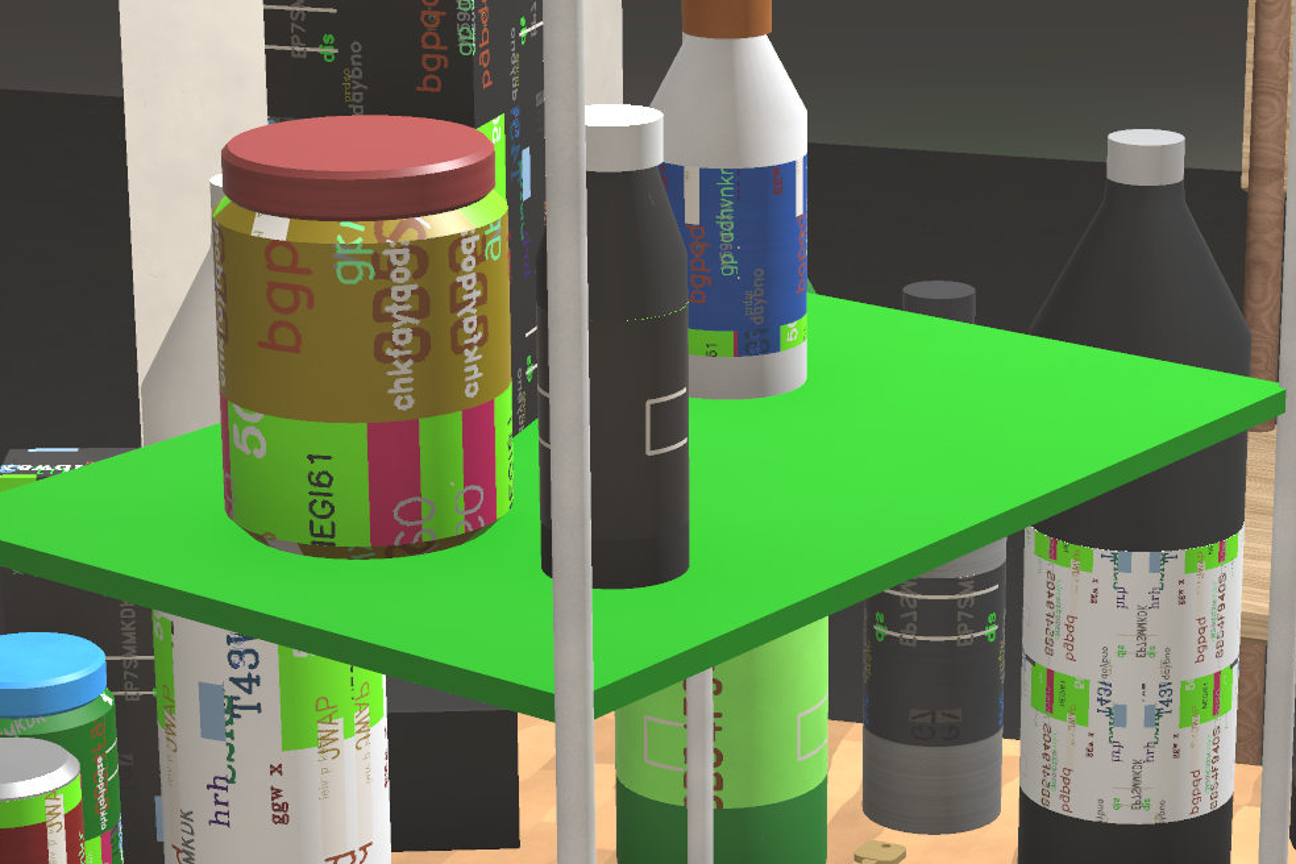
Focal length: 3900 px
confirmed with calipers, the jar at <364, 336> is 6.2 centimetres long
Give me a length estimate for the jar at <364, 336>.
It's 6.2 centimetres long.
